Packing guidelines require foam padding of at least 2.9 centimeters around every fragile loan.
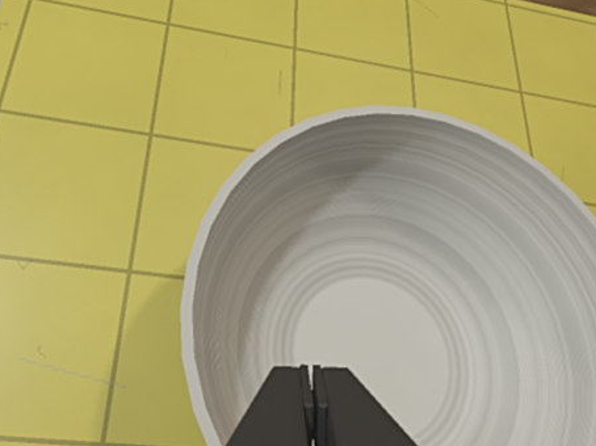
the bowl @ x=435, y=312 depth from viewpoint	22.5 centimeters
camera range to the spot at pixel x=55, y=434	17.8 centimeters
